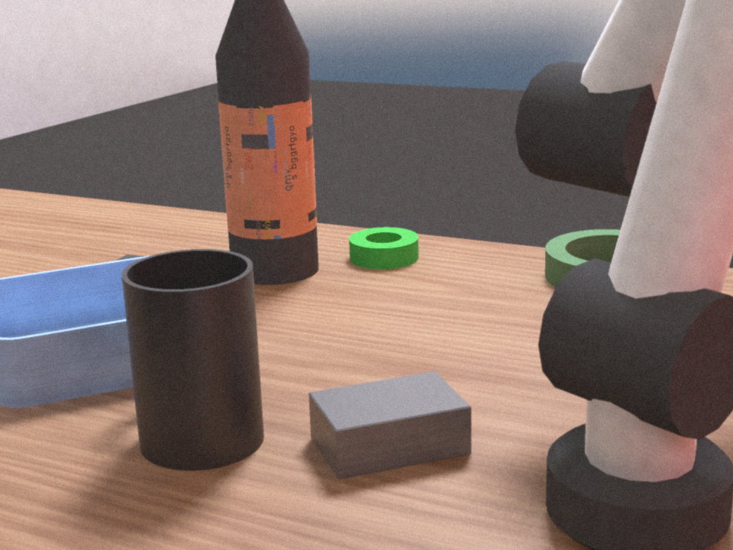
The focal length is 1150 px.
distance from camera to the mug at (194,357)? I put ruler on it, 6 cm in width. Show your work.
Physical size ≈ 6.0 cm (your figure)
Opposite edges: (132, 366), (258, 353)
Apparent size = √((258 − 132)² + (366 − 353)²) = 127 px
Depth = focal length × physical size / apparent size = 1150 × 6.0 / 127 = 54.3 cm
